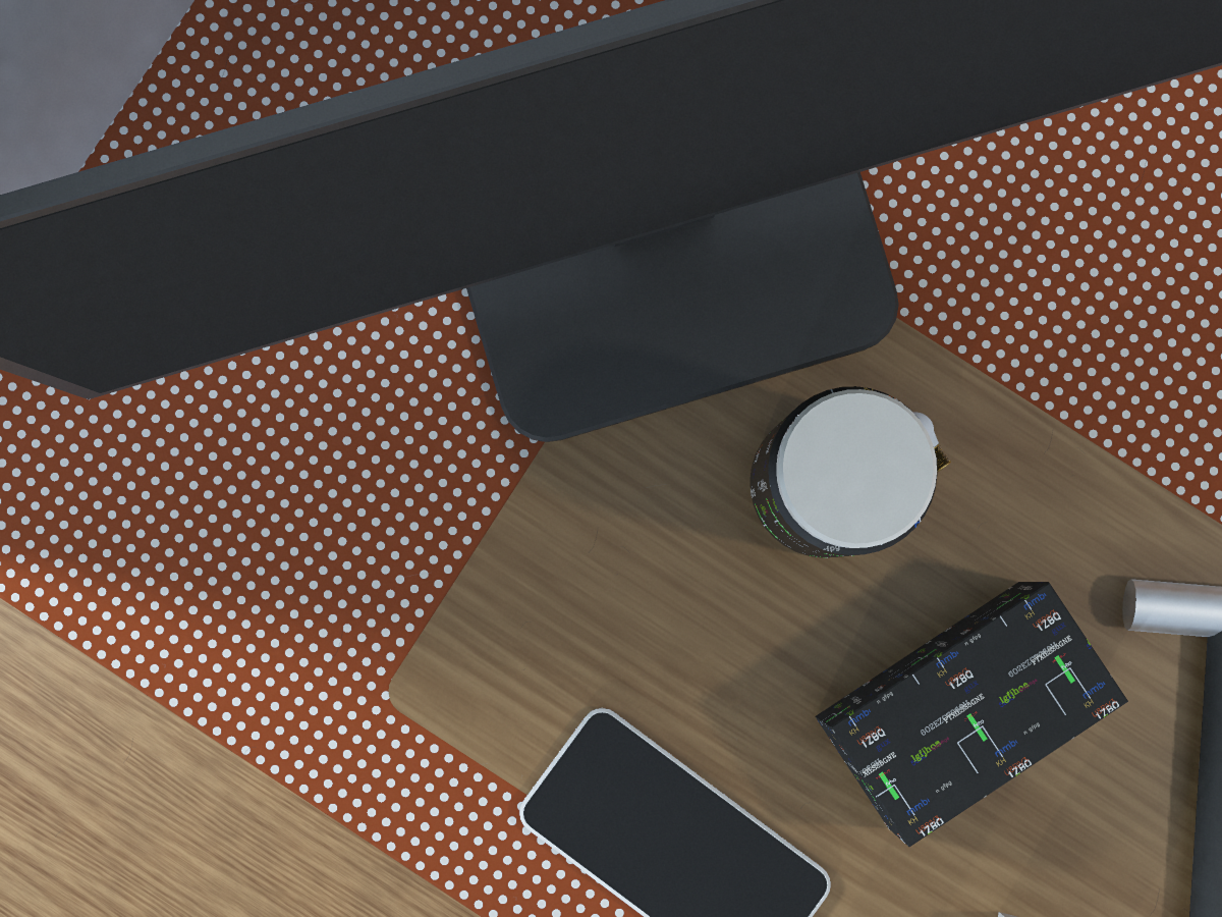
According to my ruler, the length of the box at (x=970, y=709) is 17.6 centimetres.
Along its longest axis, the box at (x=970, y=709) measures 17.6 centimetres.
